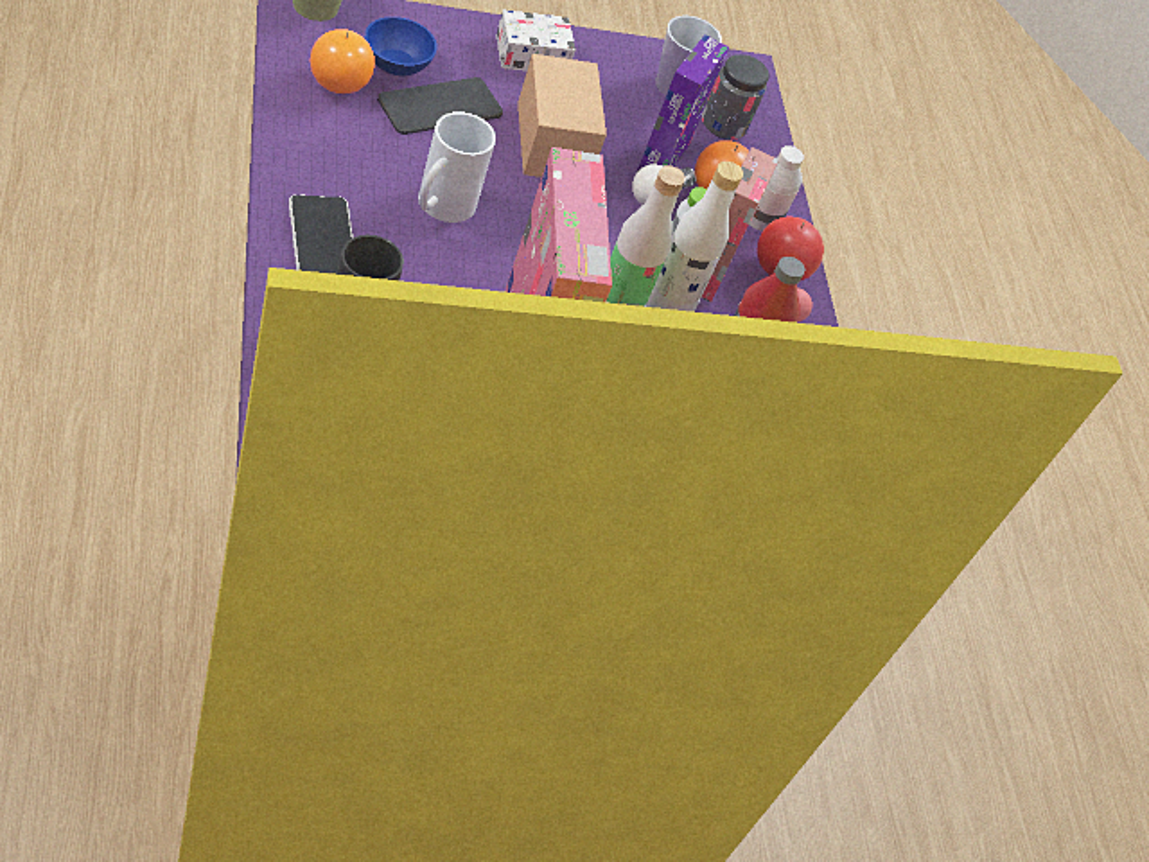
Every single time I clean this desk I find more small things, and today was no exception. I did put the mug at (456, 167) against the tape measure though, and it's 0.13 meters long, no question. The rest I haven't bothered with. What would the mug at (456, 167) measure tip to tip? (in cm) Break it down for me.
Actual size = 13.0 cm (given)
Answer: 13.0 cm
